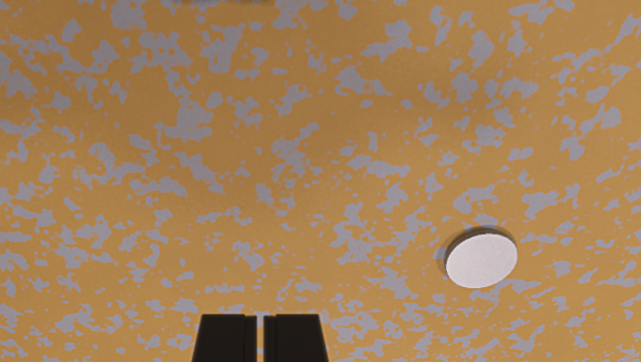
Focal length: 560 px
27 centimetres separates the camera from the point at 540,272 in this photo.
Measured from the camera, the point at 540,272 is 27 centimetres away.
